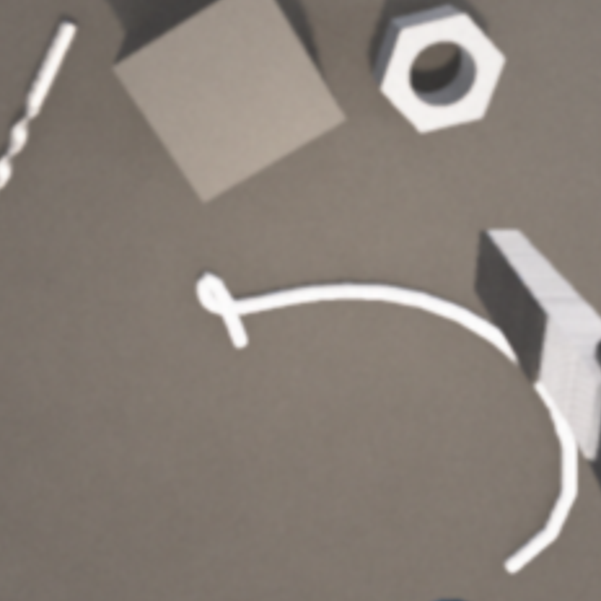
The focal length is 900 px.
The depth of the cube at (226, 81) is 27.5 cm.
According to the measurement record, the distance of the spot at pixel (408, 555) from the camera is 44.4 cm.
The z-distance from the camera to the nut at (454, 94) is 32.8 cm.
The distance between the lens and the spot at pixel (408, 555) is 44.4 cm.
